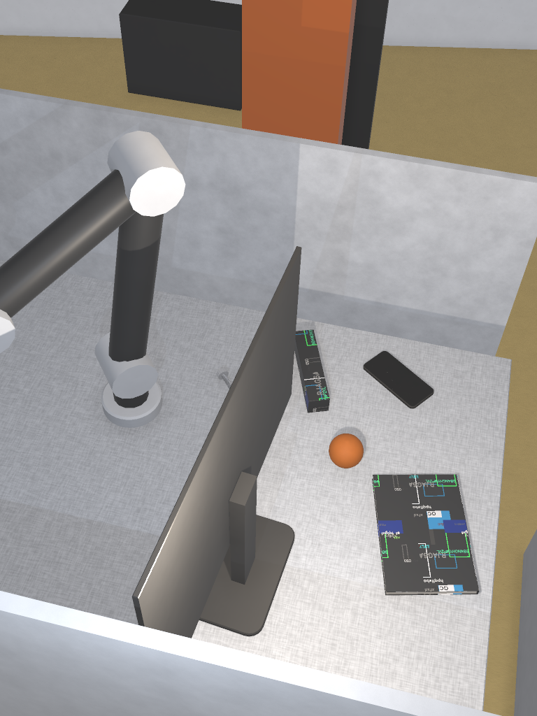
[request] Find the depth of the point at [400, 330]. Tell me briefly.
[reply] Its depth is about 2255 millimeters.
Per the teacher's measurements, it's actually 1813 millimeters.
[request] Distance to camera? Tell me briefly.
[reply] 1813 millimeters from the camera.
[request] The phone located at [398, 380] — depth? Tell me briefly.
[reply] Depth: 1447 millimeters.
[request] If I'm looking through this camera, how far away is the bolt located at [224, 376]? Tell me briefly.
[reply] That's 1436 millimeters.
